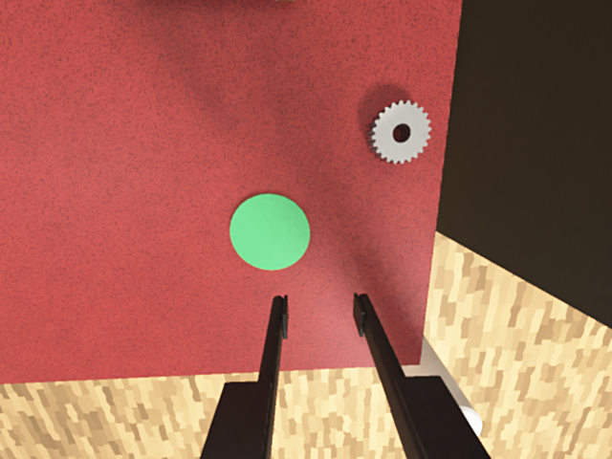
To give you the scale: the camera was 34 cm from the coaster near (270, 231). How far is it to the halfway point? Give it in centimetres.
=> 17 cm
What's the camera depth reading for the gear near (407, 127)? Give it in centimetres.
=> 28.5 cm
